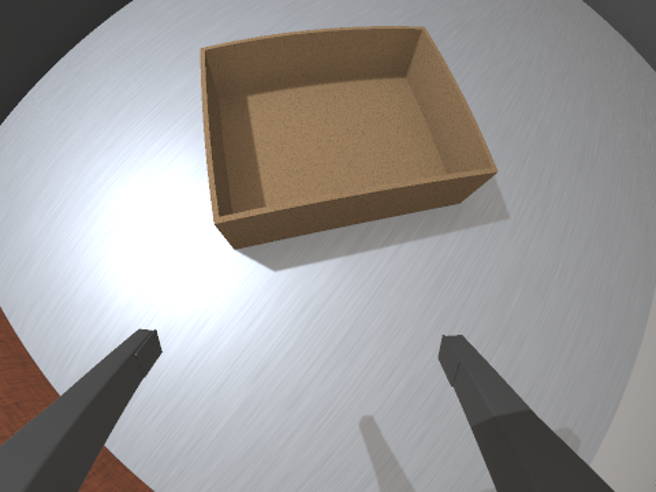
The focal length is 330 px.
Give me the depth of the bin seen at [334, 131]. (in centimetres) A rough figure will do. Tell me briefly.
The camera is 37 cm from the bin seen at [334, 131].
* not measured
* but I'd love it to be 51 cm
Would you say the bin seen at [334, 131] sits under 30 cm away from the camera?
no
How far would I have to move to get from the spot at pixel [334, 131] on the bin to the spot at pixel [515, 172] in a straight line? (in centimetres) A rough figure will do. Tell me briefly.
Straight line: 25 cm.
